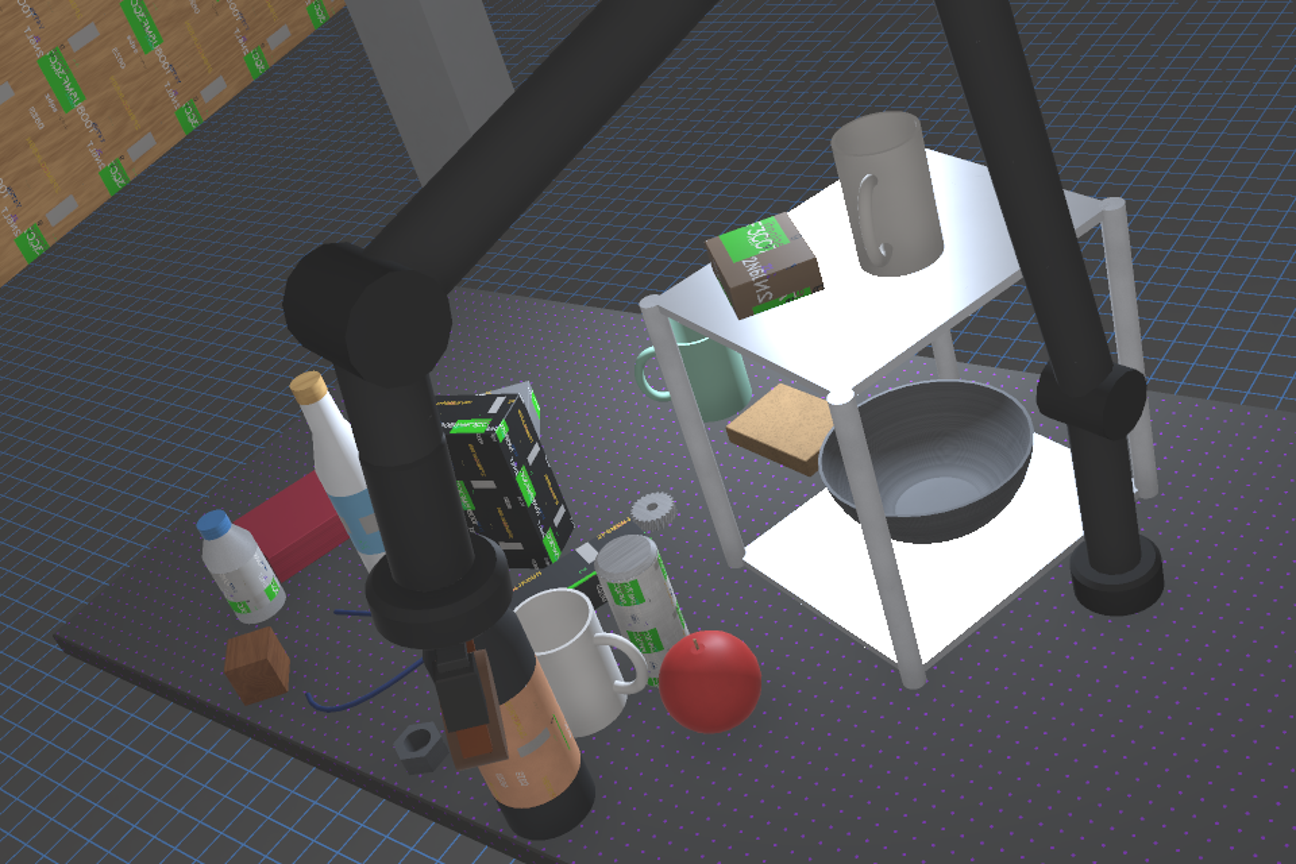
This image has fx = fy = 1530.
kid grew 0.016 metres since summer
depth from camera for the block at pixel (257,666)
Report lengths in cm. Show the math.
True size ~ 5.9 cm
Opposite edges: (227, 676), (287, 656)
Size in pixels = sqrt((287 - 227)**2 + (676 - 656)**2) = 63 px
Distance from the camera = focal length * true size / size in pixels = 1530 * 5.9 / 63 = 143.3 cm
